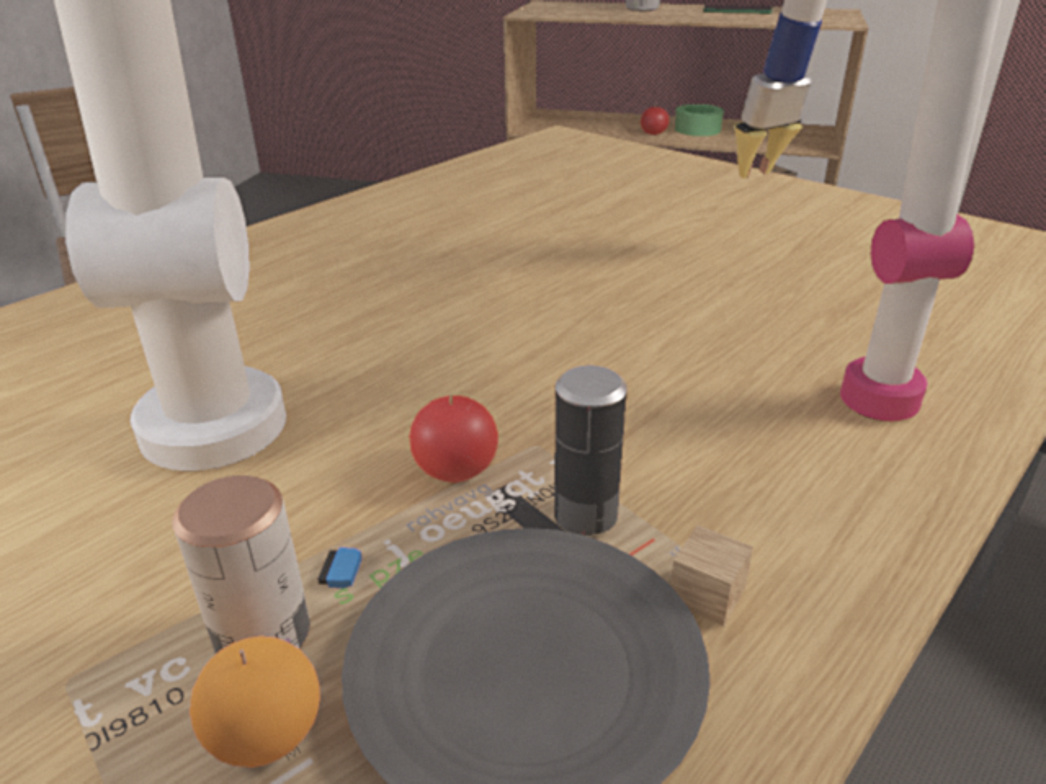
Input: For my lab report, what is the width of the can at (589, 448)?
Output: Something like 2 in.
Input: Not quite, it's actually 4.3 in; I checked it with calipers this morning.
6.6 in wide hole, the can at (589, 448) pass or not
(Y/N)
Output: Y
